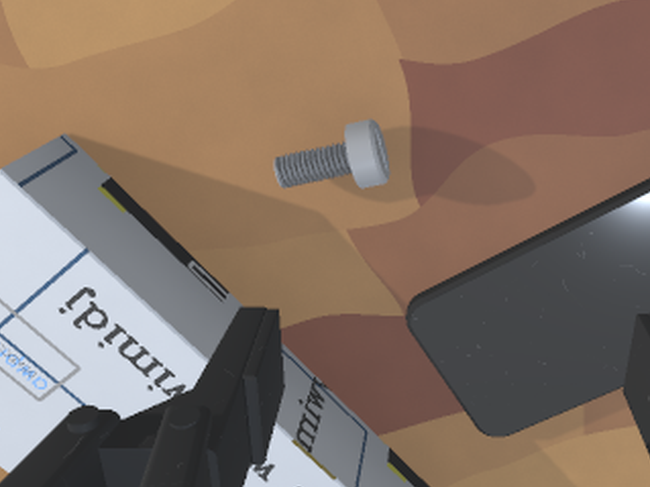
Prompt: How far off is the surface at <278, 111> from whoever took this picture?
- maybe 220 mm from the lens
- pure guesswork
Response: around 254 mm

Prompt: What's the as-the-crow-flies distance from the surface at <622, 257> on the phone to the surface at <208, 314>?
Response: around 155 mm

